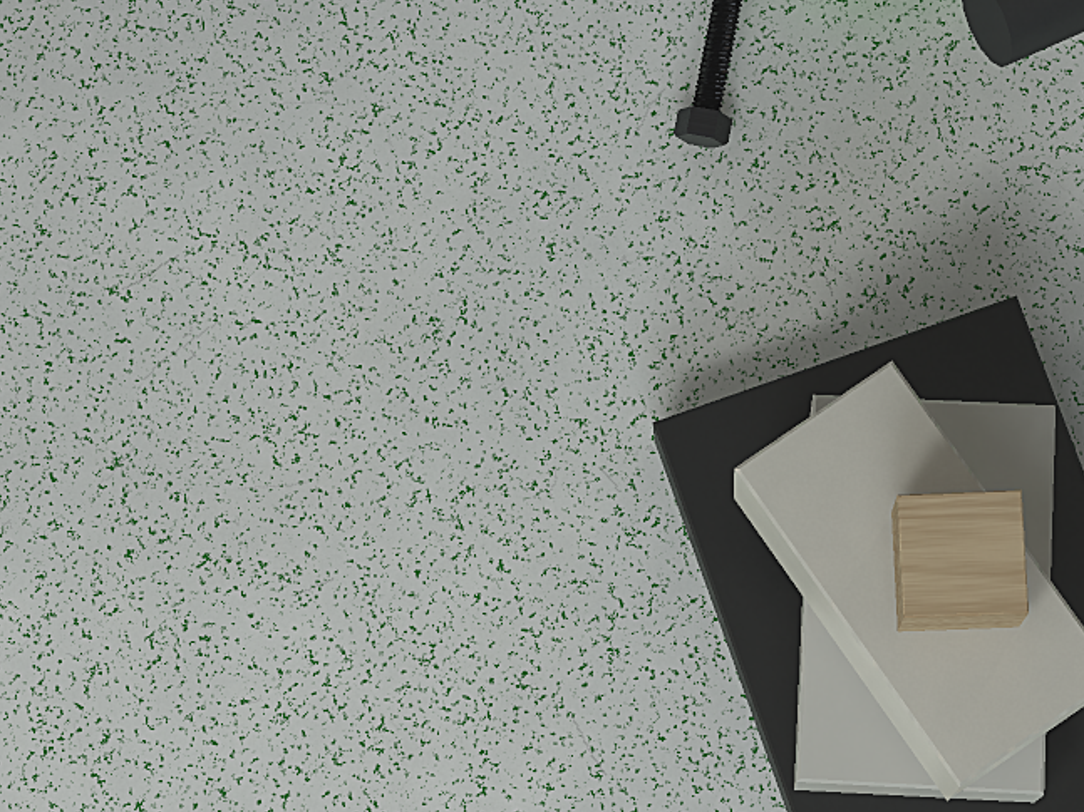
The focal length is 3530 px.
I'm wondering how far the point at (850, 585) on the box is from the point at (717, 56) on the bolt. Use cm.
17.9 centimeters

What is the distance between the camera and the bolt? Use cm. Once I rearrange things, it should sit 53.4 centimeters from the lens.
91 centimeters

